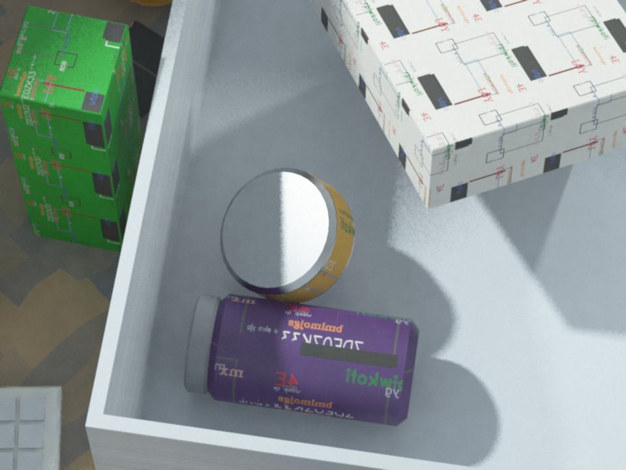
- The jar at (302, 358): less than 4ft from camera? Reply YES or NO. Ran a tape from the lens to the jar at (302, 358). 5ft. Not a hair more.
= NO.
